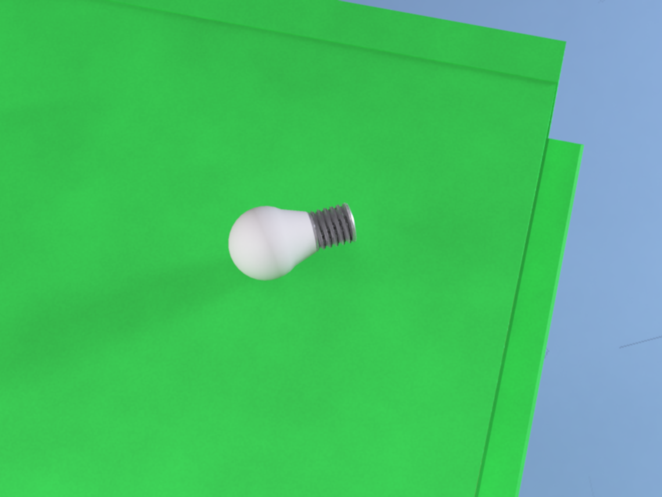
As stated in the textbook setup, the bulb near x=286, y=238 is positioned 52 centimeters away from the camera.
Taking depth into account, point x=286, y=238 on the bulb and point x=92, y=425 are 7.4 centimeters apart.
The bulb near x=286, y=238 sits 52 centimeters from the camera.
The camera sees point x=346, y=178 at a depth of 55.2 centimeters.
